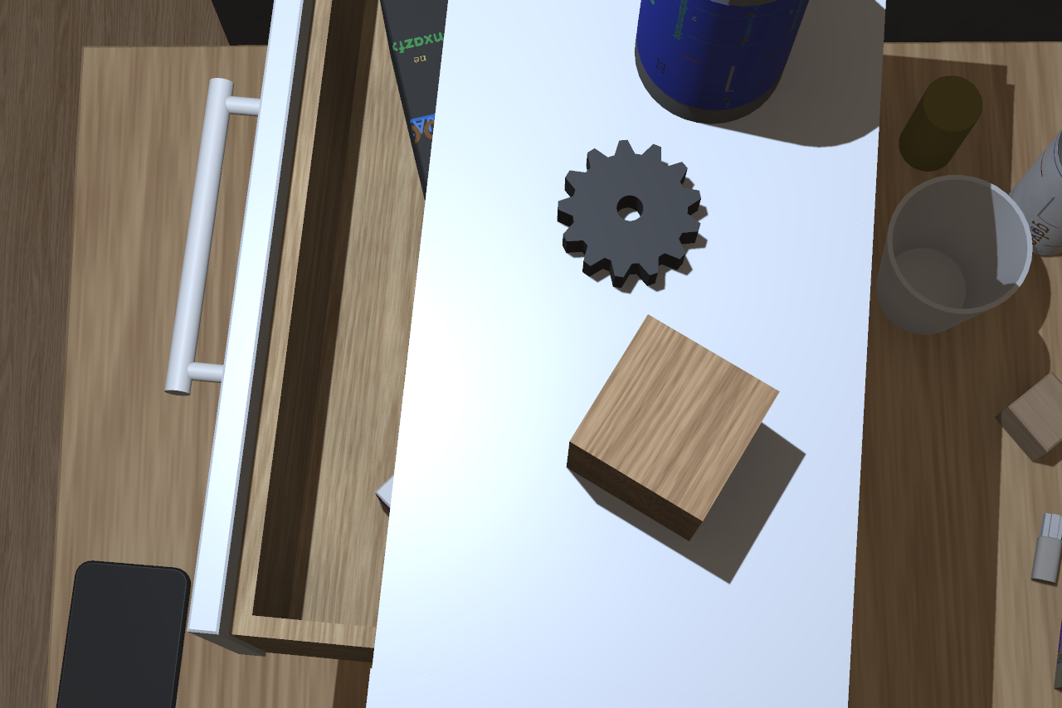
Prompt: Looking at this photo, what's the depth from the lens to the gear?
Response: 0.684 m.

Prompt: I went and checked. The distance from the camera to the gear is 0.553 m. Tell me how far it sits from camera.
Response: 0.553 m.

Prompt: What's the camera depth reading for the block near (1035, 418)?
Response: 0.894 m.

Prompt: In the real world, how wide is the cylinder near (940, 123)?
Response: 0.029 m.

